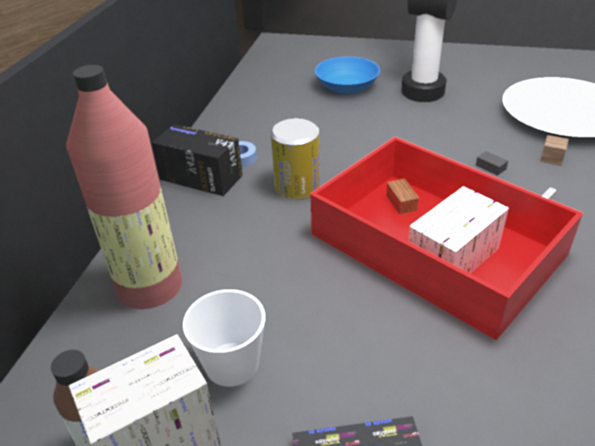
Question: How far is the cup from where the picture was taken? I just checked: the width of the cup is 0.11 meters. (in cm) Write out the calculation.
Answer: True size = 11.0 cm (as stated)
Edge pixels: (196, 354), (264, 317)
Apparent size = √((264 − 196)² + (354 − 317)²) = 77 px
Focal length ≈ 580 px
Distance = focal length × true size ÷ apparent size = 580 × 11.0 ÷ 77 = 82.9 cm
